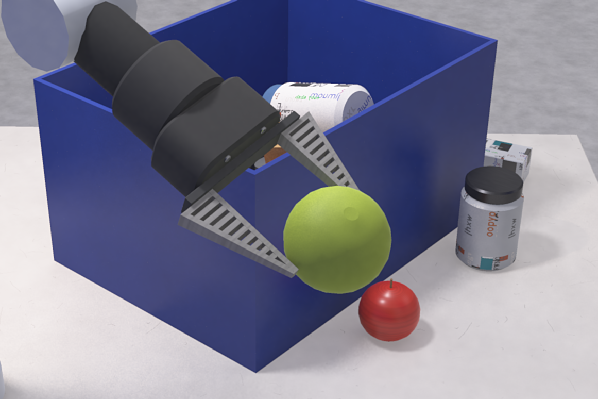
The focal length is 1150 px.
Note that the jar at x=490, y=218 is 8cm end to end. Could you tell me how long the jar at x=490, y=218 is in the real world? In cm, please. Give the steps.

True size = 8.0 cm (your figure)
There's nothing to calculate: the length is 8.0 cm.
